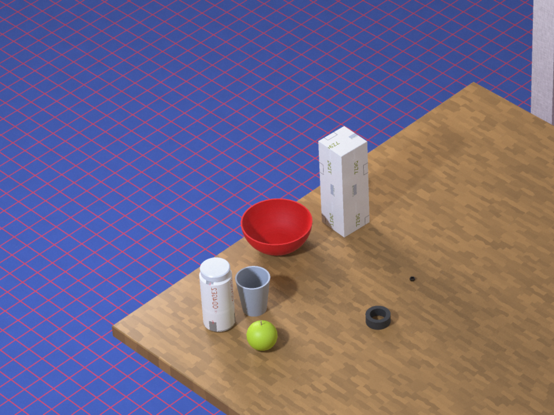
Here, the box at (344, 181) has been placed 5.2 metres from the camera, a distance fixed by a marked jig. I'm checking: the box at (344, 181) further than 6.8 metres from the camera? nope
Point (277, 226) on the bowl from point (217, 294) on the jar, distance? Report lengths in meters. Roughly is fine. approx. 0.3 metres
